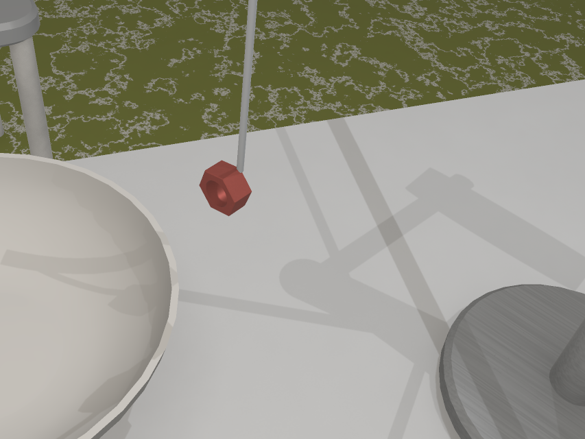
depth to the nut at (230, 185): 24.6 cm
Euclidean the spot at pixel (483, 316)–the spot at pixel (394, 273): 5.4 cm
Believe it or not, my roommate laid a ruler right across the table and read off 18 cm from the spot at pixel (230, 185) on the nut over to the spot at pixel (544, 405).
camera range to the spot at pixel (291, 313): 35.6 cm
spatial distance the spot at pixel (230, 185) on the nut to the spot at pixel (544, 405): 18 cm
